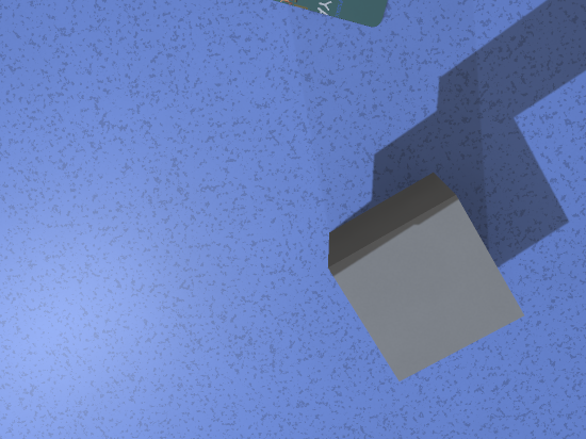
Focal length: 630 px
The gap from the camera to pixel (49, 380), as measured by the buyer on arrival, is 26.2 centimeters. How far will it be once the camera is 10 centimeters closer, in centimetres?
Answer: 16.2
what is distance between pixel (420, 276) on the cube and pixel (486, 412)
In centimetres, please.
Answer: 9.2
